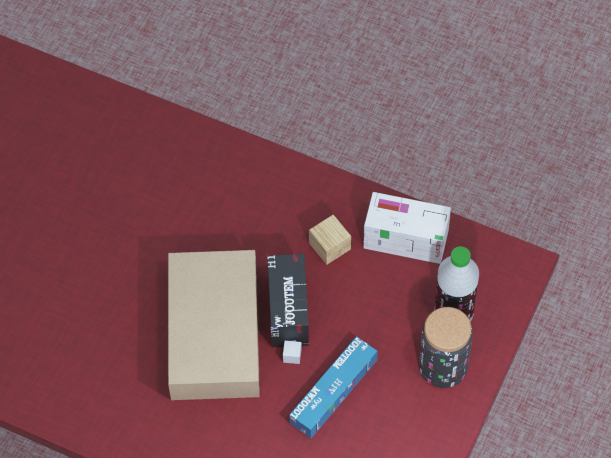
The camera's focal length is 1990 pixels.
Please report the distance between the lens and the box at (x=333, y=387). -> 10.3 feet.
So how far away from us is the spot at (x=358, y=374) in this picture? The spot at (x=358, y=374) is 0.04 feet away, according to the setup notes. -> About 10.4 feet, going by the photo. Is 0.04 feet a typo?
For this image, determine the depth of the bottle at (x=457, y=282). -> 10.2 feet.
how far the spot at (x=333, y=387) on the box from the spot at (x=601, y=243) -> 4.4 feet.
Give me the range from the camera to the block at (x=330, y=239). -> 10.7 feet.
